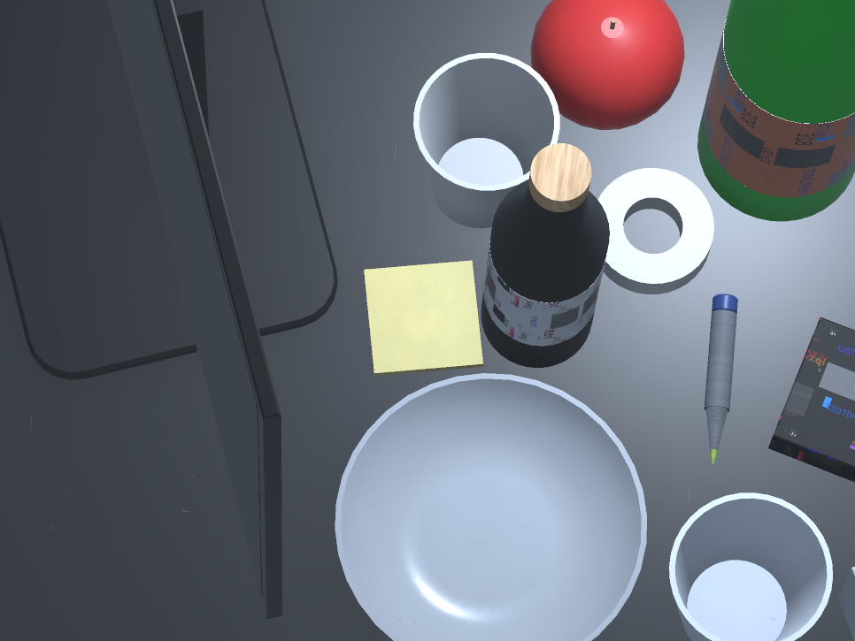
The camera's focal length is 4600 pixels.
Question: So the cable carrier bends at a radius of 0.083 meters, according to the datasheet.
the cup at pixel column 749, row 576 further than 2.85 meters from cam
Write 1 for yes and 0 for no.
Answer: 0

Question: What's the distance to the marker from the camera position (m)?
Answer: 2.44

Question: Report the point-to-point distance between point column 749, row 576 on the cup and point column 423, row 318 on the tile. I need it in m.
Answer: 0.22

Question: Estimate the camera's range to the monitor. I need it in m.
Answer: 2.47

